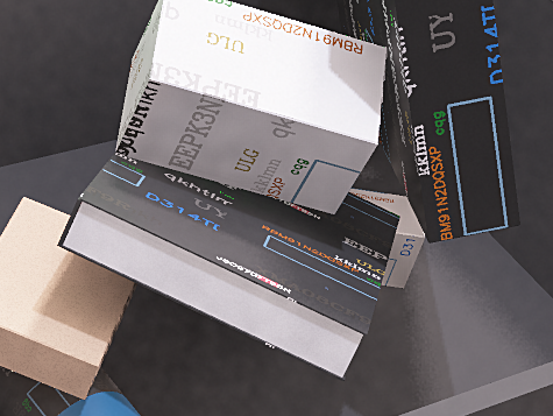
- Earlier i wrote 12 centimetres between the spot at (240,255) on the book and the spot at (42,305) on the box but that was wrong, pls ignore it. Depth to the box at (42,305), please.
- Around 126 centimetres.
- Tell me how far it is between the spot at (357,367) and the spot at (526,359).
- Around 12 centimetres.
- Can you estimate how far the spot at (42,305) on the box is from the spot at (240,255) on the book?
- Around 11 centimetres.
